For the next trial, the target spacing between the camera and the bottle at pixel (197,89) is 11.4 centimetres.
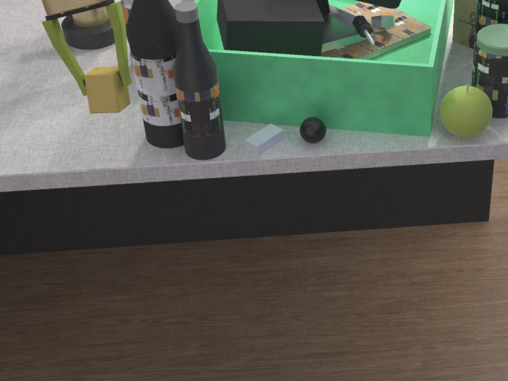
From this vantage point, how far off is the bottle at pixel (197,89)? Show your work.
Physical span ~ 5.9 cm
Edges: (175, 83), (217, 77)
Span in pixels = sqrt((217 - 175)**2 + (83 - 77)**2) = 42 px
Focal length ~ 920 px
Depth = focal length * physical span / span in pixels = 920 * 5.9 / 42 = 129.2 cm
